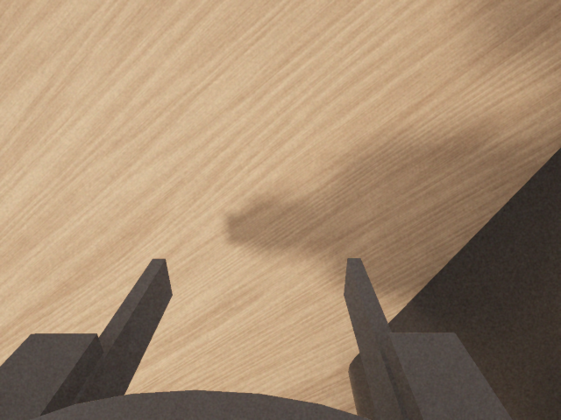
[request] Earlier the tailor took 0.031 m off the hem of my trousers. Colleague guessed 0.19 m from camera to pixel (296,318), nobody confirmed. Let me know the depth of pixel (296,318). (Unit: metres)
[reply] 0.16 m.
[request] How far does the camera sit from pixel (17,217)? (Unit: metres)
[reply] 0.14 m.
